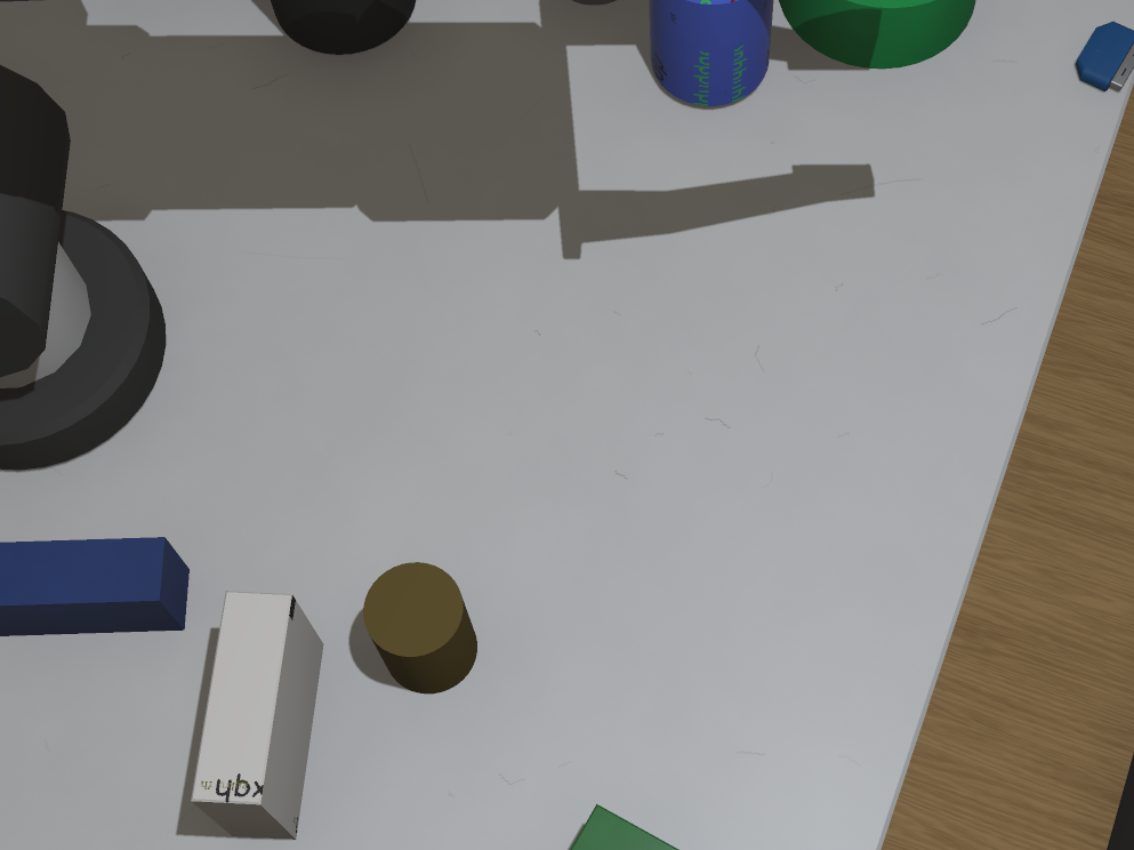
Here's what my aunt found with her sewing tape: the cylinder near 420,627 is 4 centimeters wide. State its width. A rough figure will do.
4 centimeters.

